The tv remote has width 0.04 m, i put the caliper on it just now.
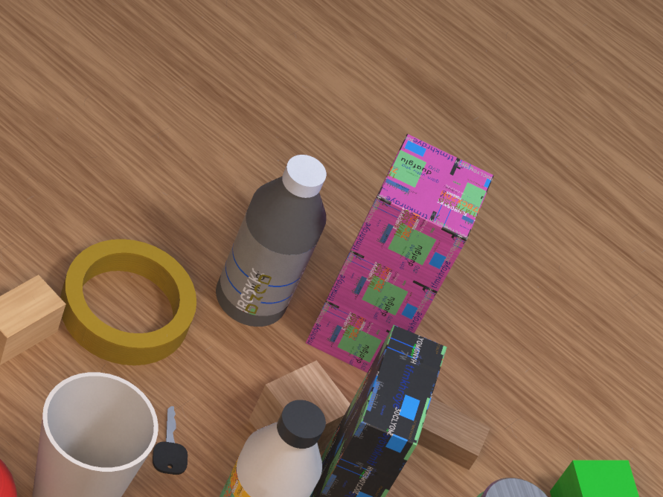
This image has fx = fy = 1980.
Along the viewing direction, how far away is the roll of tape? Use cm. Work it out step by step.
Physical size ≈ 10.1 cm
Endpoints: (65, 279), (190, 325)
Size in pixels = √((190 − 65)² + (325 − 279)²) = 133 px
Depth = focal length × physical size / size in pixels = 1980 × 10.1 / 133 = 150.4 cm
